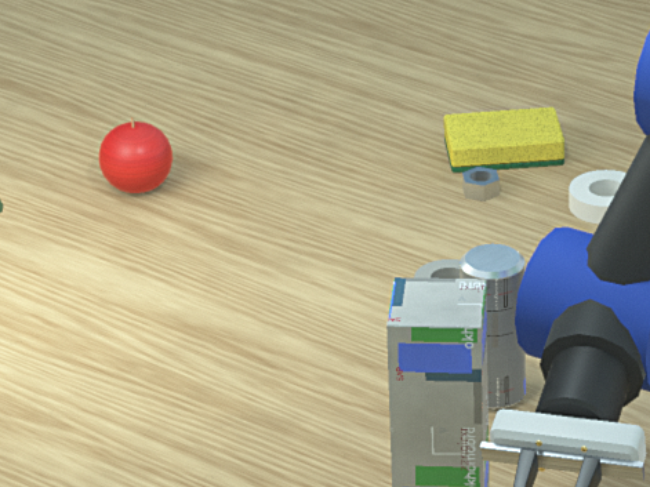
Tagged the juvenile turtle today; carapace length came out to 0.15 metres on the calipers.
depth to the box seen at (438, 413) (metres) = 2.44
